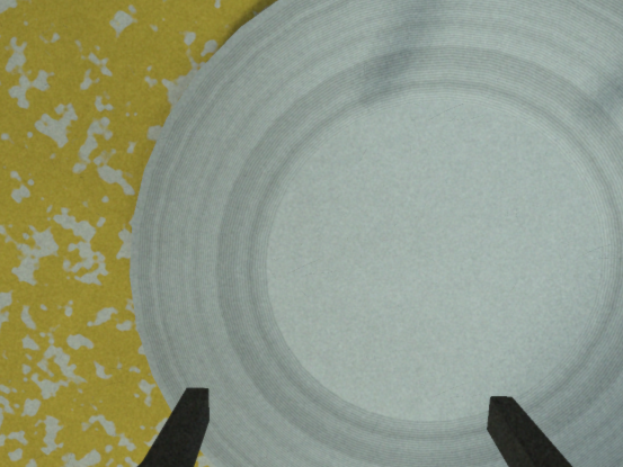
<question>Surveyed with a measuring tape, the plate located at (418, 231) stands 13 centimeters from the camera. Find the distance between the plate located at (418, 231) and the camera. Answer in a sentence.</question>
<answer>In camera coordinates, the plate located at (418, 231) has a depth of 13 centimeters.</answer>
